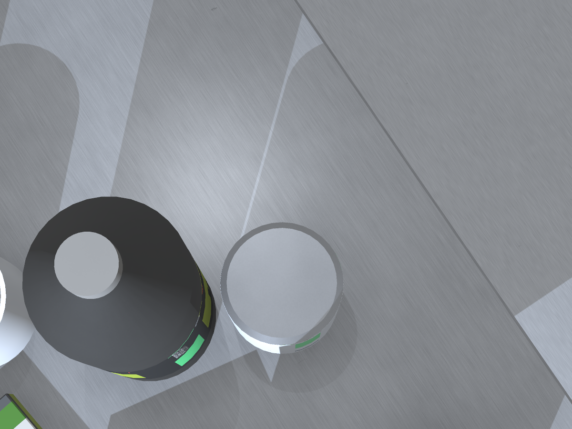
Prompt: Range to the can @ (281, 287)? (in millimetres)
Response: 888 mm.

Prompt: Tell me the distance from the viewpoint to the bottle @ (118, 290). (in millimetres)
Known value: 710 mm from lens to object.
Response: 710 mm.

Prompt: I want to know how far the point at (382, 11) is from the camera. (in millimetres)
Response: 1993 mm.

